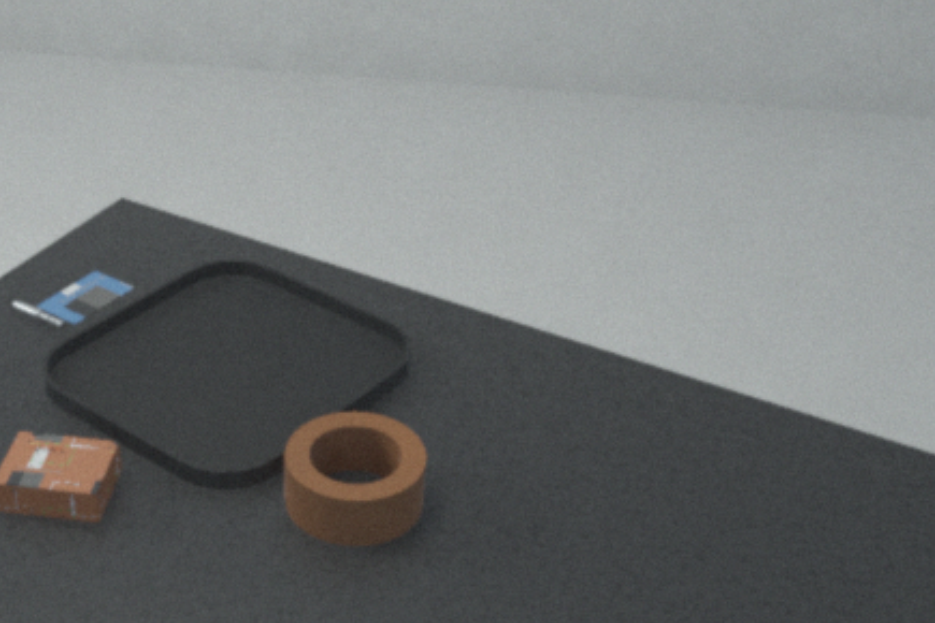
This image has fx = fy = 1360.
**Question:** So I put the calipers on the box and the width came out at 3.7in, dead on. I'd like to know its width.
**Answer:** 3.7in

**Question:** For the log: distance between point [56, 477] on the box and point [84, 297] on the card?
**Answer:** 12.7in

